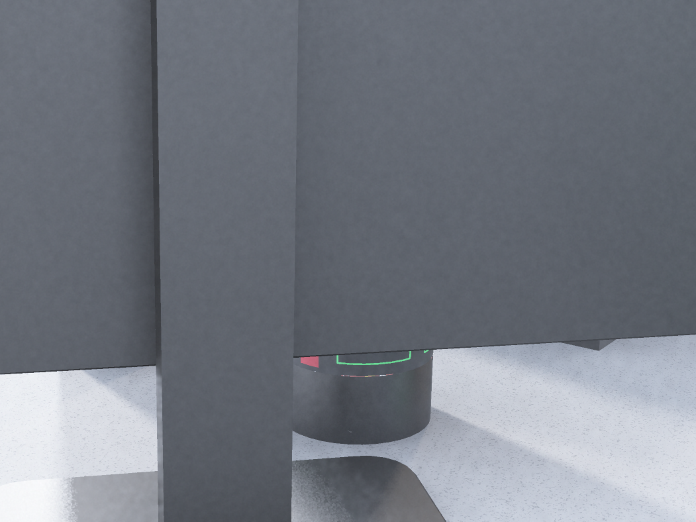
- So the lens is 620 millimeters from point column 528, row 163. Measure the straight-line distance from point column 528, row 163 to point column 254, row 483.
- approx. 184 millimeters
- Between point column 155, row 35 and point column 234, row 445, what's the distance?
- approx. 175 millimeters
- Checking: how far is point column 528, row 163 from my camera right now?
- 620 millimeters
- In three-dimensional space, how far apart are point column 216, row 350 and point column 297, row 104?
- approx. 108 millimeters
